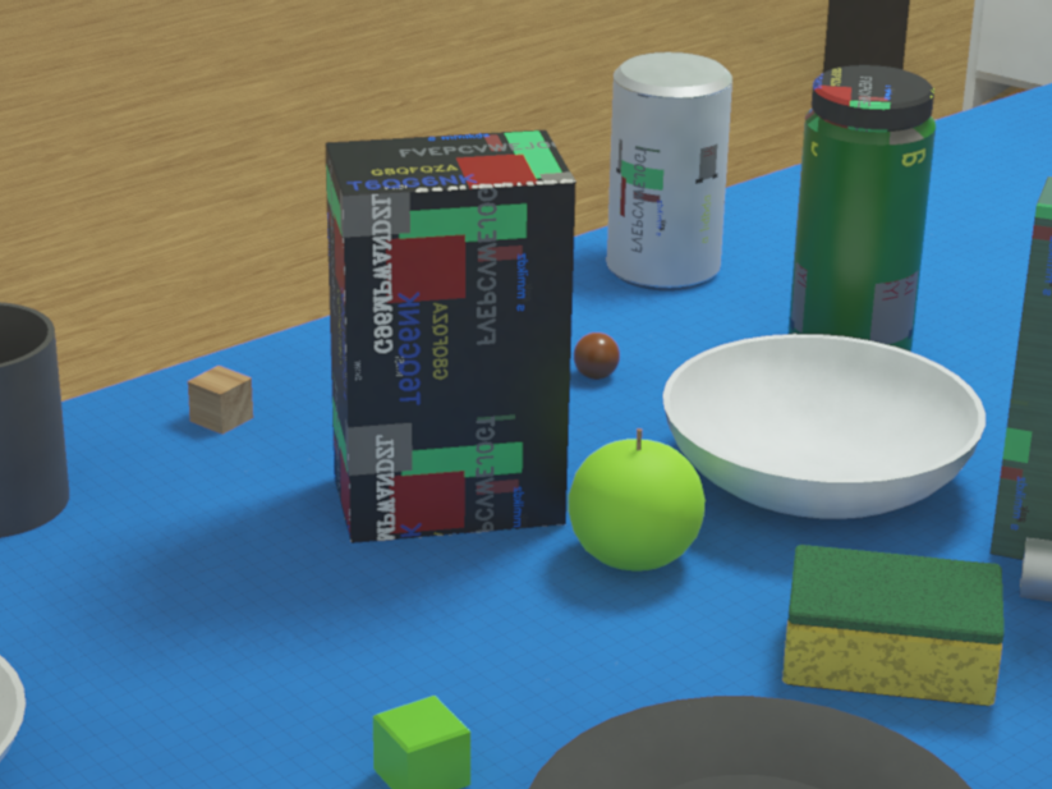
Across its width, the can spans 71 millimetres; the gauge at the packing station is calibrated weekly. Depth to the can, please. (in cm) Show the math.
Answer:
Real span ≈ 7.1 cm, as given
Edges: (610, 167), (725, 175)
Apparent span = √((725 − 610)² + (175 − 167)²) = 115 px
Focal length ≈ 2300 px
Depth = focal length × real span / apparent span = 2300 × 7.1 / 115 = 142.0 cm
